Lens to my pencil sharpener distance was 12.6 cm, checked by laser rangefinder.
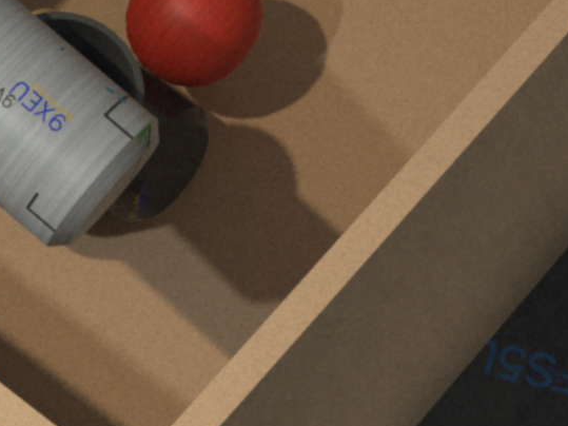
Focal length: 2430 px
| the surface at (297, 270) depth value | 110.3 cm. |
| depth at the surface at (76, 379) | 108.3 cm. |
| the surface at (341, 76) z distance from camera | 114.8 cm. |
